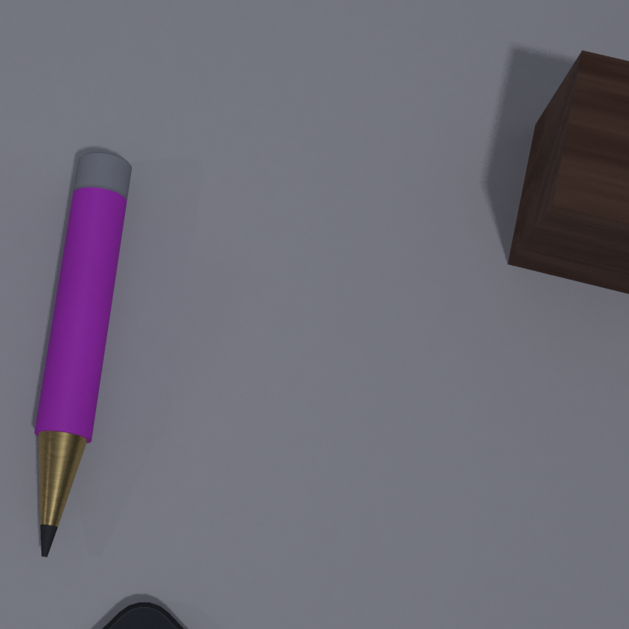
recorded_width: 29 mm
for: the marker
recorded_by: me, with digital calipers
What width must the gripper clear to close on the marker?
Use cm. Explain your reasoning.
Physical size = 2.9 cm (given)
There's nothing to calculate: the width is 2.9 cm.
